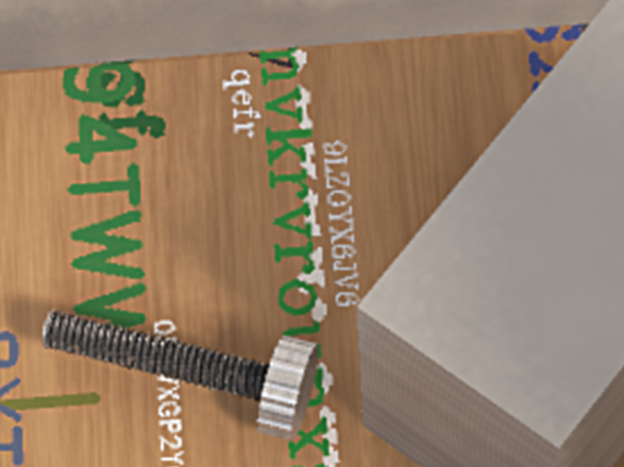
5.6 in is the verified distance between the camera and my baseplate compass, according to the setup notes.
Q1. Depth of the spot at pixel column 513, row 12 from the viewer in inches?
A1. 26.5 in

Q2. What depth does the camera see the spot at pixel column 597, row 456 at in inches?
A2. 20 in

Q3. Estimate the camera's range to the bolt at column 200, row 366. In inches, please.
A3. 20.9 in

